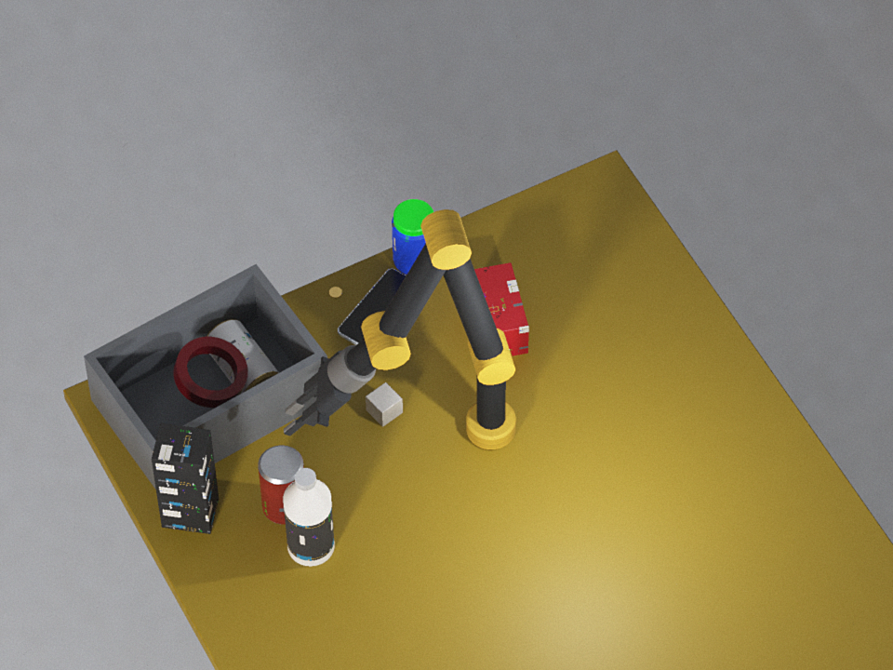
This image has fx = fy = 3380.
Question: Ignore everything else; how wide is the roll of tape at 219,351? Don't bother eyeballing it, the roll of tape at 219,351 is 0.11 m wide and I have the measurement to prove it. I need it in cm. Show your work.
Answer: Real size = 11.0 cm (from the question)
No estimate is needed, so the answer is 11.0 cm.
